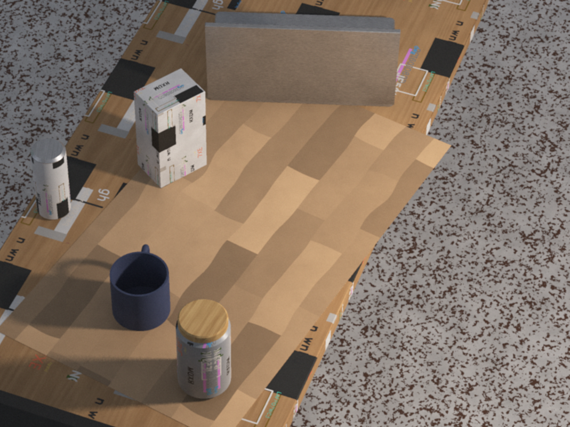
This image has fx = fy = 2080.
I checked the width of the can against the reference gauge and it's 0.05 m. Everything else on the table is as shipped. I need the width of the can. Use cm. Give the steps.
Physical size ≈ 5.0 cm (given)
There's nothing to calculate: the width is 5.0 cm.
